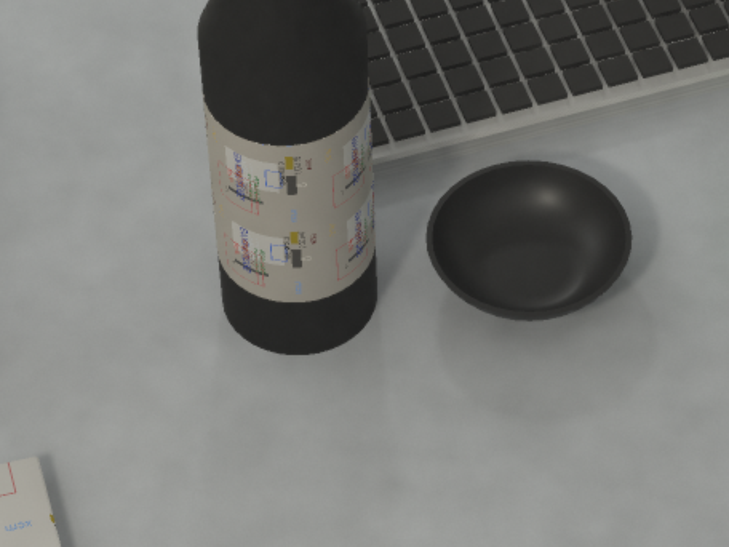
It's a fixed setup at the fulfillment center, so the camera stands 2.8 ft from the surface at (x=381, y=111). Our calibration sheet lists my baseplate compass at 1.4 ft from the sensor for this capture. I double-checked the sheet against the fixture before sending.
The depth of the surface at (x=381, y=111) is 2.8 ft.
